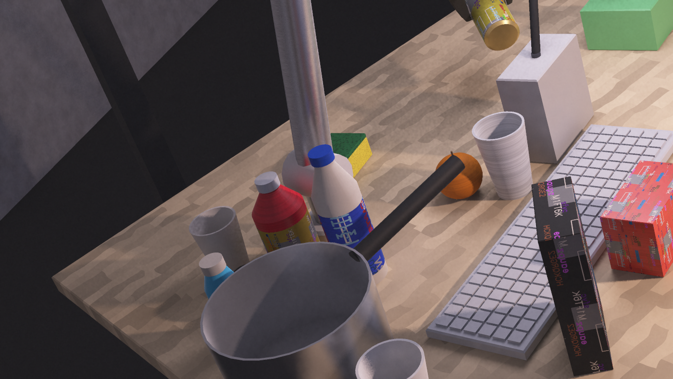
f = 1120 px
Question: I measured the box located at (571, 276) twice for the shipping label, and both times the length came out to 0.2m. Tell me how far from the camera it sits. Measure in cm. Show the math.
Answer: Real size = 20.0 cm (as stated)
Endpoints: (547, 181), (593, 372)
Size in pixels = sqrt((593 - 547)^2 + (372 - 181)^2) = 196 px
Depth = focal length * real size / size in pixels = 1120 * 20.0 / 196 = 114.3 cm
